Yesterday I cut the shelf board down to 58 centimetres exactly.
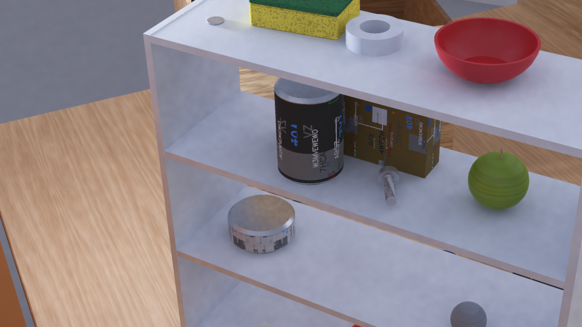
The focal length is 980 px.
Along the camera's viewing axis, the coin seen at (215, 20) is 108 centimetres out.
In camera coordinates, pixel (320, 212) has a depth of 128 centimetres.
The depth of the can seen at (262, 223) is 121 centimetres.
